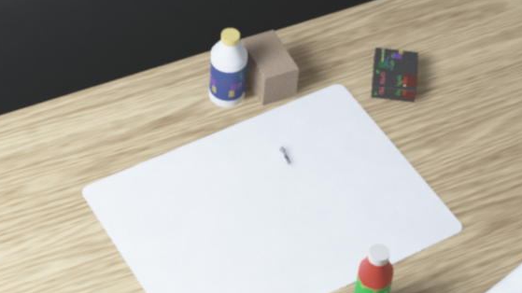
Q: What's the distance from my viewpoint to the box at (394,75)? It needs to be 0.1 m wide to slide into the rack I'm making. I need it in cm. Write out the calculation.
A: Physical size ≈ 7.5 cm
Edges: (373, 73), (417, 77)
Size in the image = √((417 − 373)² + (77 − 73)²) = 44 px
Focal length ≈ 1500 px
Distance from the camera = focal length × physical size / size in the image = 1500 × 7.5 / 44 = 255.7 cm
